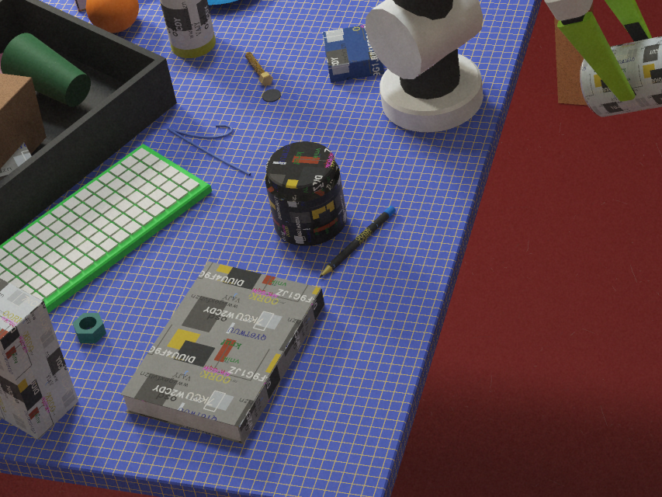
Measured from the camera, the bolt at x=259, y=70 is 2.28 m away.
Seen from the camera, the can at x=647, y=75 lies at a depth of 1.82 m.
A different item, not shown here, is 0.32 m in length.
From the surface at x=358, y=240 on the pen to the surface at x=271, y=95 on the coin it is 0.31 m.
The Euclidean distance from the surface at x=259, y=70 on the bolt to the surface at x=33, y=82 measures 0.3 m.
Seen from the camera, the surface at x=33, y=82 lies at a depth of 2.26 m.
